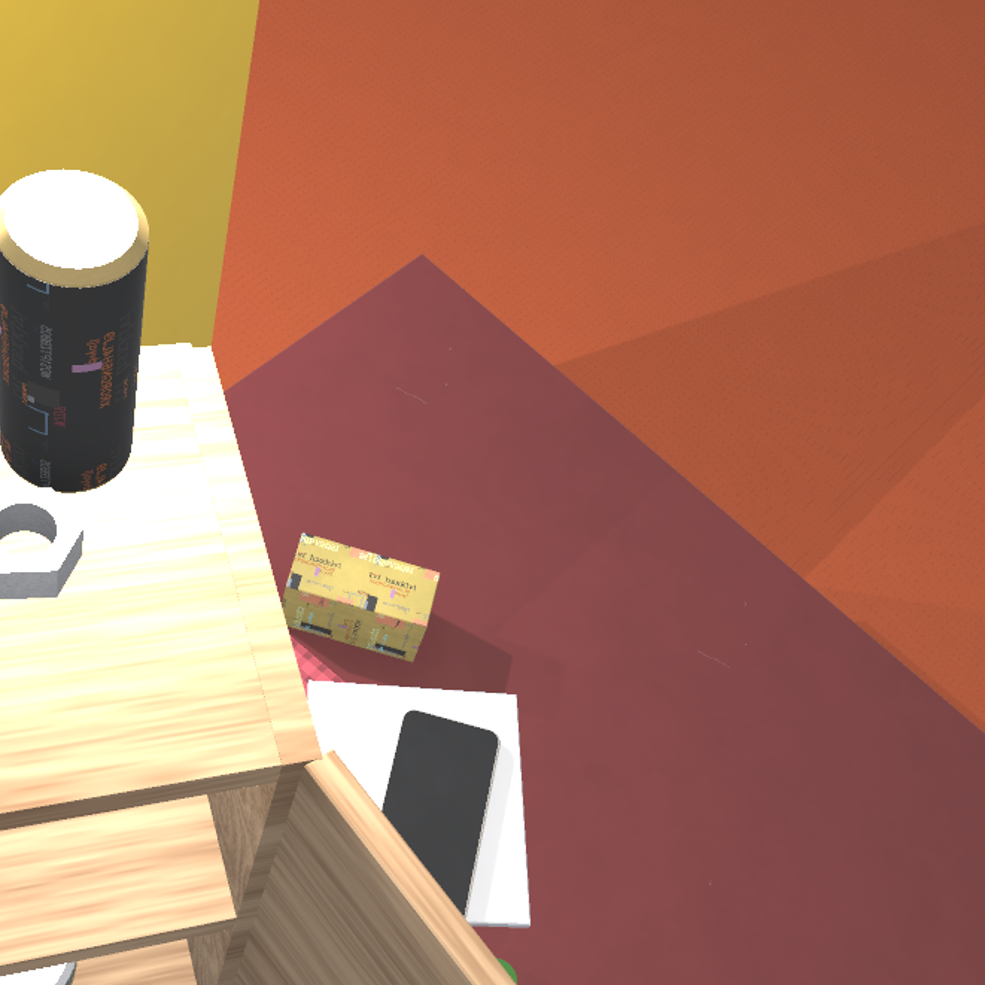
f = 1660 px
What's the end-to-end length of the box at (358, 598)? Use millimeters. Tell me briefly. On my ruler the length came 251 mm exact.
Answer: Using the given value, 251 mm.
